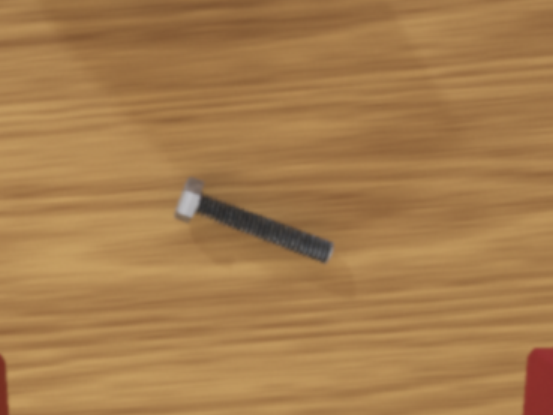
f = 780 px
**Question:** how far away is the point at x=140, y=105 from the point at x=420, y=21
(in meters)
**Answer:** approx 0.056 metres

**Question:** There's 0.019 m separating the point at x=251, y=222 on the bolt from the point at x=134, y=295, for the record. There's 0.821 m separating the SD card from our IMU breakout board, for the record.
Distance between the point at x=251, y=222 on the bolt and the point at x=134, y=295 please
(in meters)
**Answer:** It's 0.019 metres.

